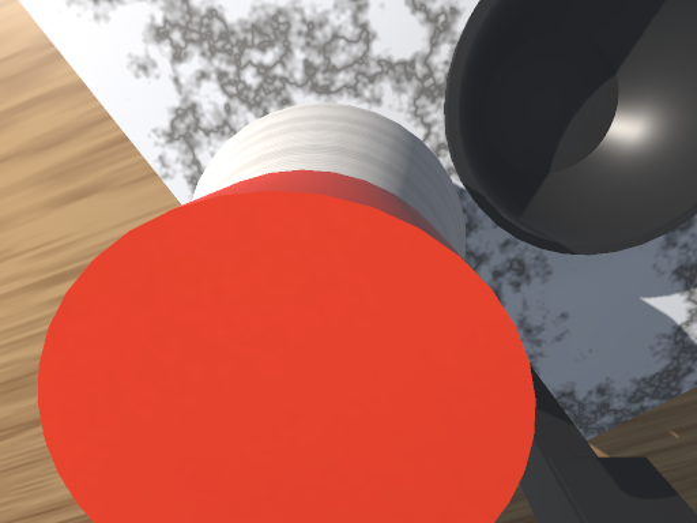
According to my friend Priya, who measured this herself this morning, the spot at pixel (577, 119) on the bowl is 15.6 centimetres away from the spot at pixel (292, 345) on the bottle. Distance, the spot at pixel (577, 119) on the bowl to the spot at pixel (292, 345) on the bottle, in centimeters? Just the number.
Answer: 15.6
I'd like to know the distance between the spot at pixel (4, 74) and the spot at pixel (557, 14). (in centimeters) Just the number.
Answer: 19.1
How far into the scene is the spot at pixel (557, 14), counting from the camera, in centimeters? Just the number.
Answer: 12.8
